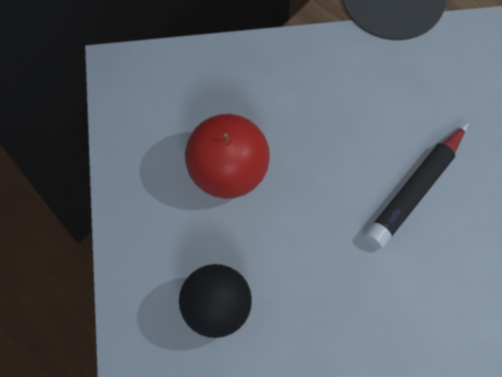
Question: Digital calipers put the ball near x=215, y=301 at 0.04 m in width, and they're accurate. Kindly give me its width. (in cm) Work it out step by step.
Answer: Actual span ≈ 4.0 cm (your figure)
Answer: 4.0 cm
